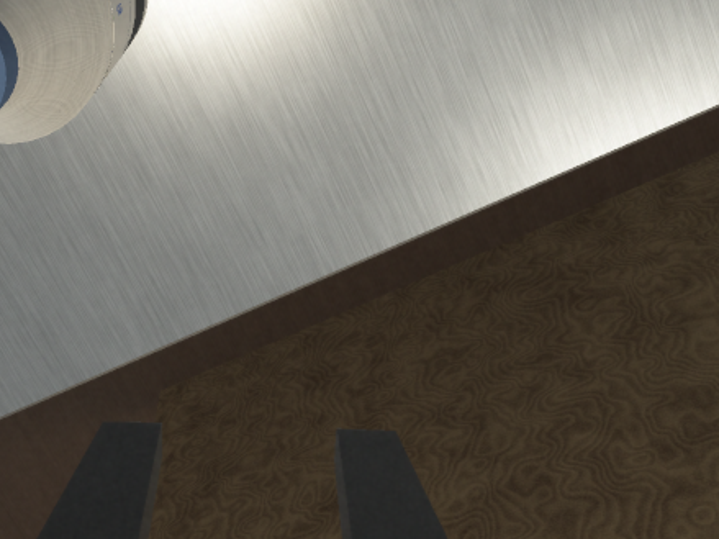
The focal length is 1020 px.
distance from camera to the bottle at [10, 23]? The camera is 9.5 inches from the bottle at [10, 23].
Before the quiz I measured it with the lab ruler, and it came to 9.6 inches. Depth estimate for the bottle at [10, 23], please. 9.6 inches, as you mentioned.
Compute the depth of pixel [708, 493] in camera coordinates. 30.5 inches.
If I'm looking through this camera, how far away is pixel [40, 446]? The depth is 52.6 inches.
